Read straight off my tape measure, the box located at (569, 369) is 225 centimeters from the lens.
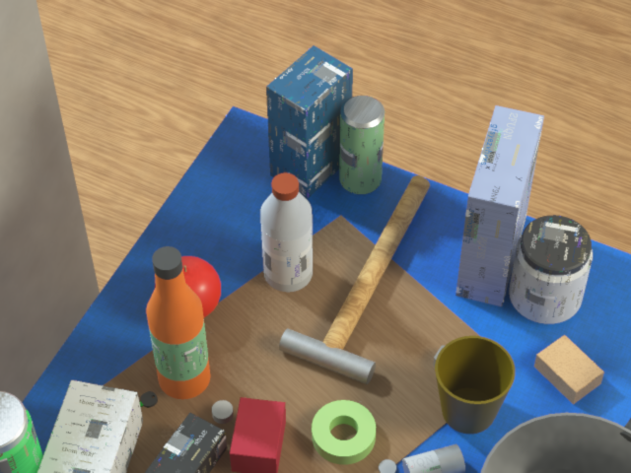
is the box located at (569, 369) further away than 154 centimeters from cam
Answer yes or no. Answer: yes
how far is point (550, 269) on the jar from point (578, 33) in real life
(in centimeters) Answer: 191 centimeters
